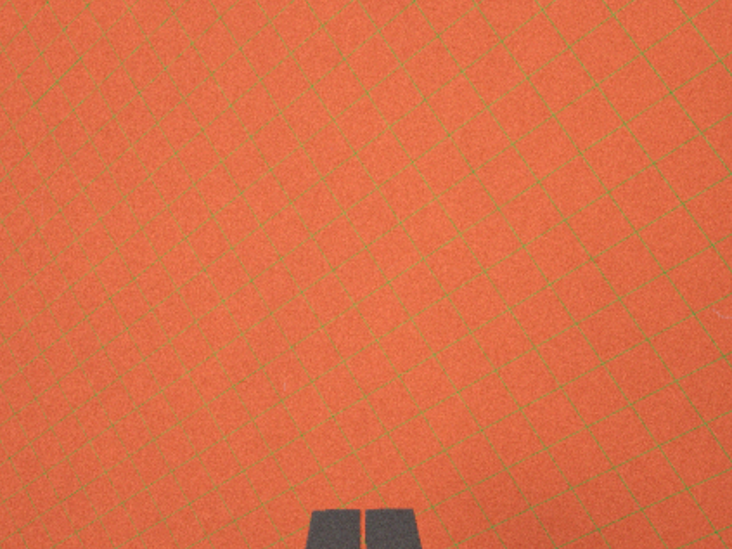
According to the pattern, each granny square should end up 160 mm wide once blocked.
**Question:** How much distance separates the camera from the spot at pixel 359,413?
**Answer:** ~151 mm

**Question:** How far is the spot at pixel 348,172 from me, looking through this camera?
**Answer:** ~151 mm

